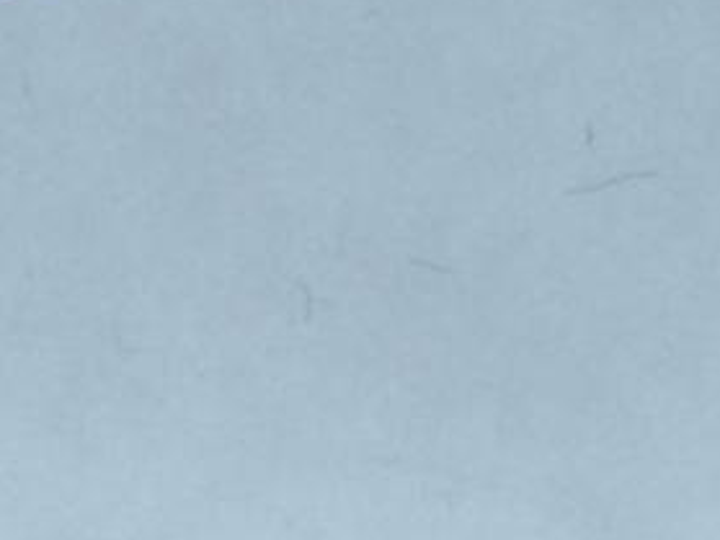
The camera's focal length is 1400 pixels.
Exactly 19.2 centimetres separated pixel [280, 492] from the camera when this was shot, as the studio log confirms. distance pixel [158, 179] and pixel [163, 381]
2.7 centimetres.
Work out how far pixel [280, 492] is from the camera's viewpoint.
19.2 centimetres.
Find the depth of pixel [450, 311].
18.4 centimetres.
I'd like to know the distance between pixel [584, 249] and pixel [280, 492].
5.3 centimetres.
